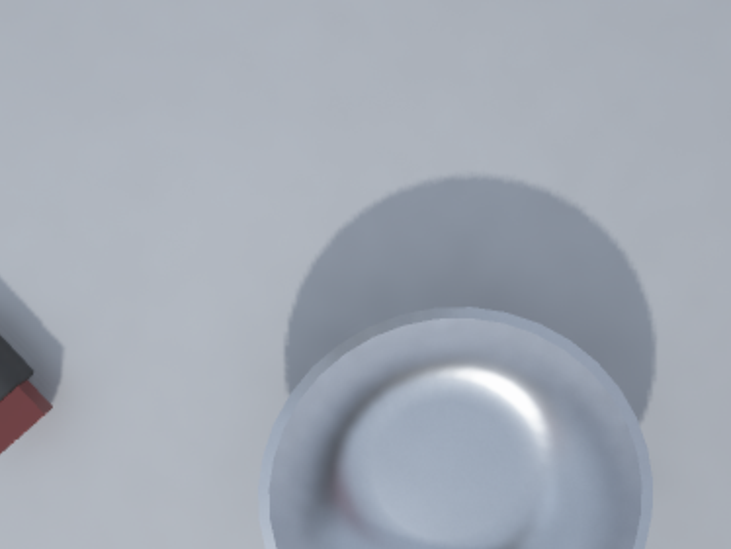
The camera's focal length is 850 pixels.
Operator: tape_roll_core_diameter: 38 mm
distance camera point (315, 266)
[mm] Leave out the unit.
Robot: 249
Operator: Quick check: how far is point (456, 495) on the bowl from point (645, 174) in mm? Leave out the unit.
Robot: 110
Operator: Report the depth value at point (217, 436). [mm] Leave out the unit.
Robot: 255
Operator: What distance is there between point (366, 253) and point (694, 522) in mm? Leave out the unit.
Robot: 130
